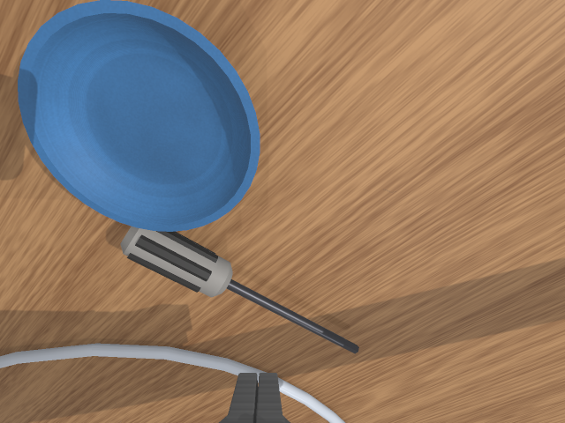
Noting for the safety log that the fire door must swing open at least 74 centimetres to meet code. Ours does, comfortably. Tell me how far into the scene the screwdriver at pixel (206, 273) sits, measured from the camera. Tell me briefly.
The screwdriver at pixel (206, 273) sits about 14.2 centimetres away.
